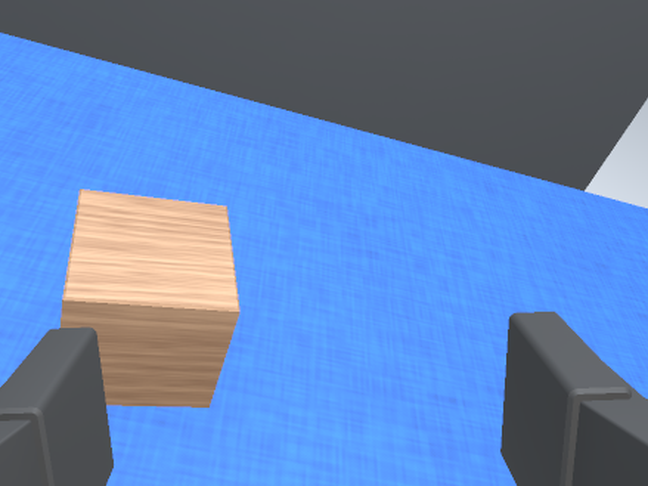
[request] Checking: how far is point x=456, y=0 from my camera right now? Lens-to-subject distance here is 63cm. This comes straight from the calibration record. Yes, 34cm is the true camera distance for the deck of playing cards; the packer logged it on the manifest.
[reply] 63cm
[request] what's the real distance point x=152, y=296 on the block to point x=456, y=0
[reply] 57cm
